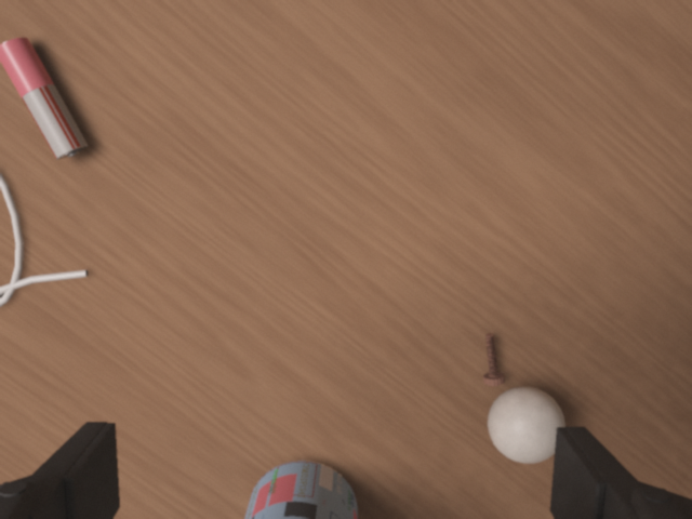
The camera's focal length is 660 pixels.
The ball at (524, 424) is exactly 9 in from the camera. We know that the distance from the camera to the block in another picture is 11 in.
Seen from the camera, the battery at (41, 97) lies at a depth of 9 in.
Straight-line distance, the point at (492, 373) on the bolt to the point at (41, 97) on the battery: 7 in.
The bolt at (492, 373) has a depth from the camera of 10 in.
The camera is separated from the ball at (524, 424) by 9 in.
